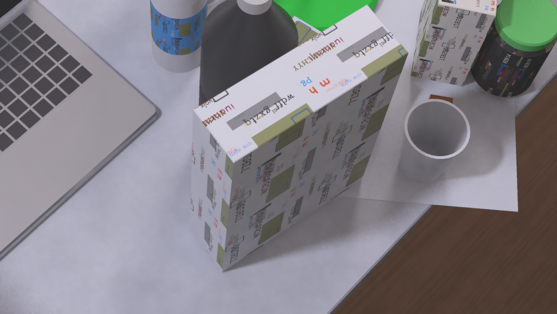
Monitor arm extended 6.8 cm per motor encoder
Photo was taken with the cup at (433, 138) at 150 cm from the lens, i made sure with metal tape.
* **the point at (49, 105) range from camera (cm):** 148.7
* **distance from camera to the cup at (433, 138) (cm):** 150
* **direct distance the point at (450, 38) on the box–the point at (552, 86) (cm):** 120.1
